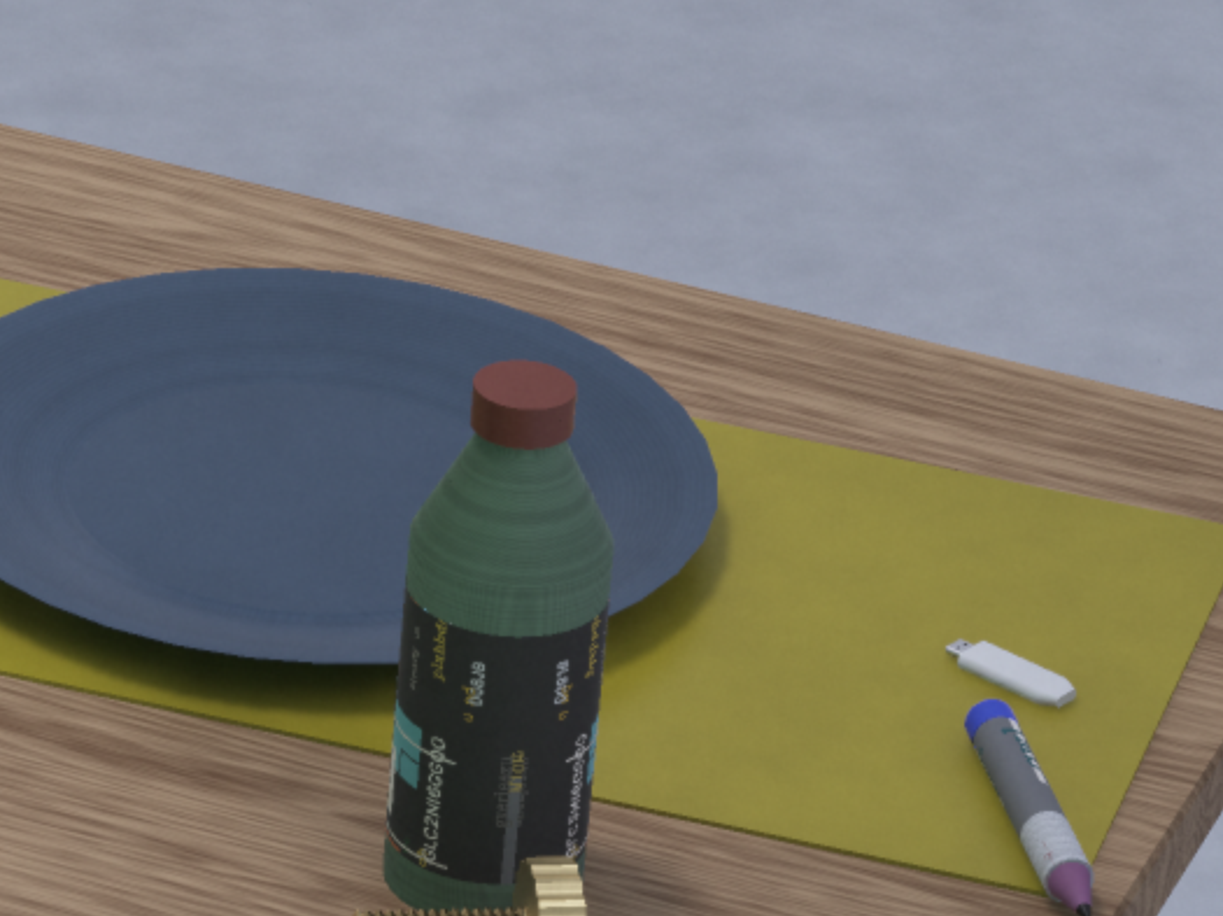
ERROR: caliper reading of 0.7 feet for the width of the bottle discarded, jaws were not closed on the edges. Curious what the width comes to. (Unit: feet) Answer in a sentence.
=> I'd say 0.2 feet.
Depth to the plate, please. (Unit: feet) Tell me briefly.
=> Depth: 9.8 feet.
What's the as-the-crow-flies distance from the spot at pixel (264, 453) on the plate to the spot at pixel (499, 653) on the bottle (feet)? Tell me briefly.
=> Around 1 foot.
